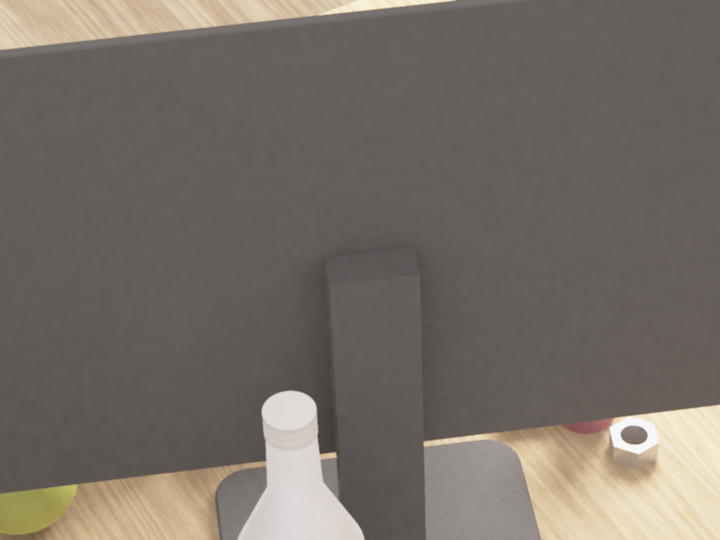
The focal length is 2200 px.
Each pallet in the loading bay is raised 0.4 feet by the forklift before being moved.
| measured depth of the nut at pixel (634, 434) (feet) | 5.2 |
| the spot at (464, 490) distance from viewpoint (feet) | 5.1 |
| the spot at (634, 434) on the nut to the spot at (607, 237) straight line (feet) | 0.9 |
